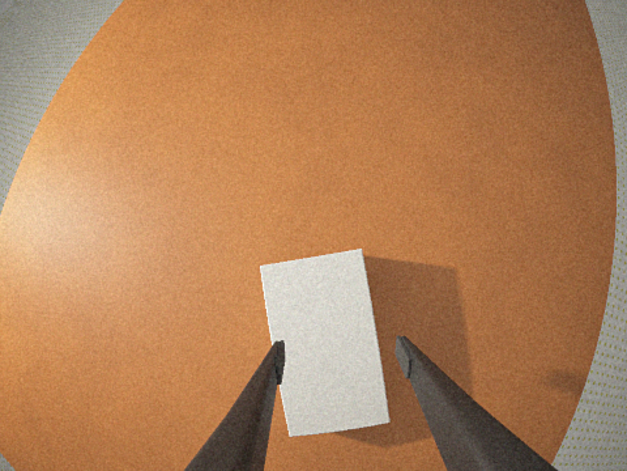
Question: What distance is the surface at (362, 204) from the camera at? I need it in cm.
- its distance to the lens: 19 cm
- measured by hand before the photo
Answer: It's 19 cm.

